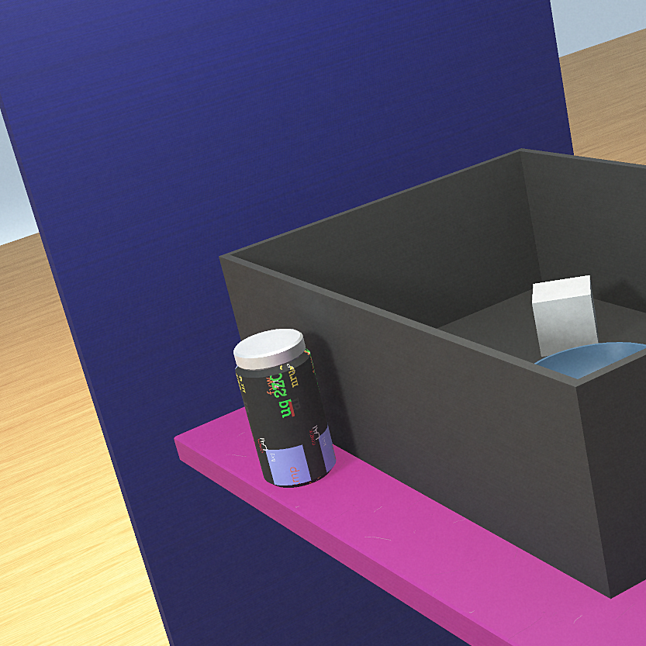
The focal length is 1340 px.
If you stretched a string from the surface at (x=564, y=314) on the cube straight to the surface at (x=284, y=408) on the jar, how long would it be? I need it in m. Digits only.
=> 0.34
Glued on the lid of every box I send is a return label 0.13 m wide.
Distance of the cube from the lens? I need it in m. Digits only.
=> 1.39
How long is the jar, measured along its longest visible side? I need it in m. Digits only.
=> 0.15
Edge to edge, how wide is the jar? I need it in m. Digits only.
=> 0.07
